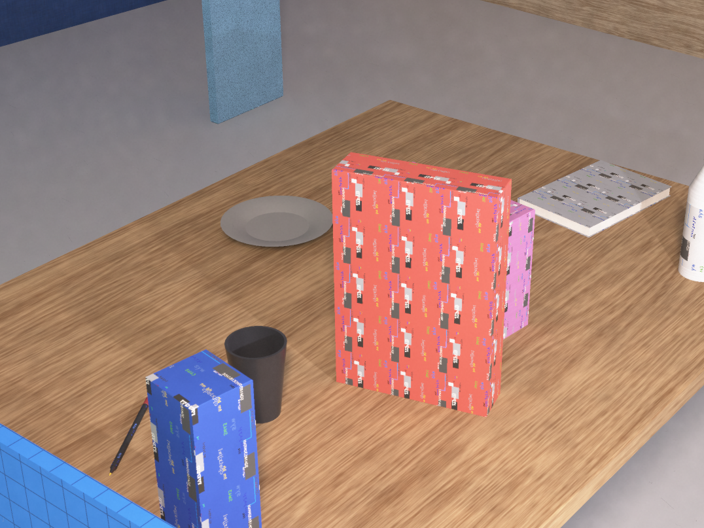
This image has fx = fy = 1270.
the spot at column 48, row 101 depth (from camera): 4.25 meters
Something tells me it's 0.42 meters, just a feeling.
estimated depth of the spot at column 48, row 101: 4.25 meters
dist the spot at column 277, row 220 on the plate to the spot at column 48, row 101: 2.53 meters
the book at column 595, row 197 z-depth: 1.96 meters
